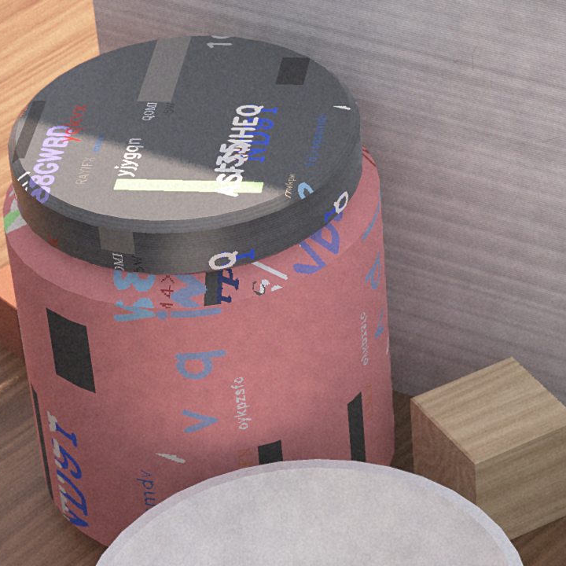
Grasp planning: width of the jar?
3.4 inches
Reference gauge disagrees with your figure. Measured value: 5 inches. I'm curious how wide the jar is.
5 inches
